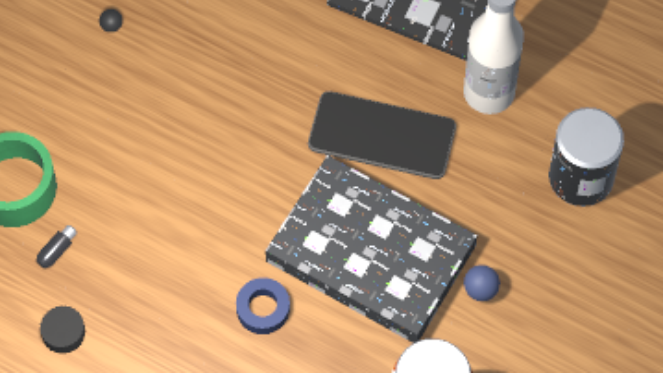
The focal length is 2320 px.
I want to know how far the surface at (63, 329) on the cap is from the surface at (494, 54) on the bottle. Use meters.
about 0.56 metres
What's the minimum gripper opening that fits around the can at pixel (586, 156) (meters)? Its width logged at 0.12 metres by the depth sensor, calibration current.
0.12 metres
